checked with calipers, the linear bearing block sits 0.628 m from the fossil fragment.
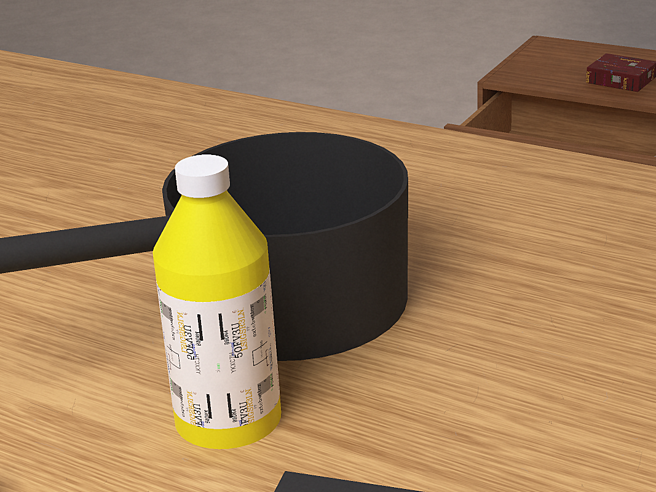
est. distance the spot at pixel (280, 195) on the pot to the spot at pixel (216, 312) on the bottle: 0.262 m
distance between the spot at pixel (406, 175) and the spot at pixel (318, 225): 0.127 m
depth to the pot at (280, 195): 0.975 m
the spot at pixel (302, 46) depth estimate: 3.935 m
